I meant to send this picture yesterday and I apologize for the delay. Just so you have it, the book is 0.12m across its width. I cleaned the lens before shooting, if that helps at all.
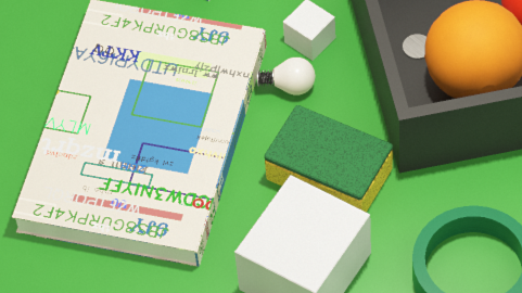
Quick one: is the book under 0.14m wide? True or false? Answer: True.
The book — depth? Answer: 1.36m.
